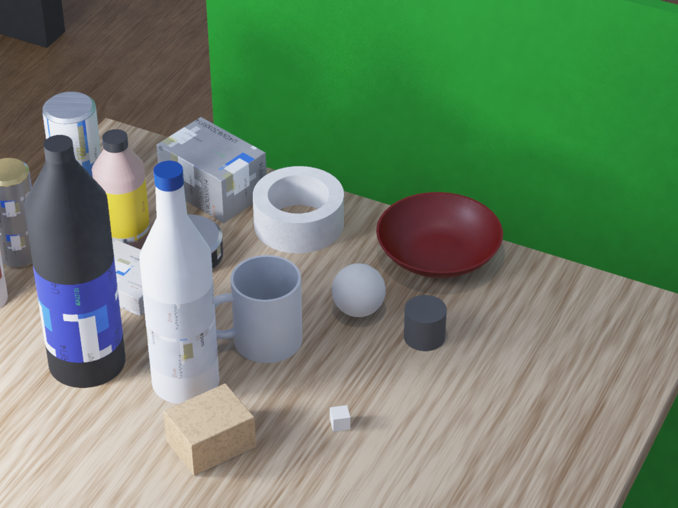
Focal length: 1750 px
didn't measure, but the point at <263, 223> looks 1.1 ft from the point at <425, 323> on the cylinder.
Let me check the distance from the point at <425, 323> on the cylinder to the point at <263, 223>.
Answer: 0.9 ft
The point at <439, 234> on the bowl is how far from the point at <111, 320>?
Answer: 1.5 ft
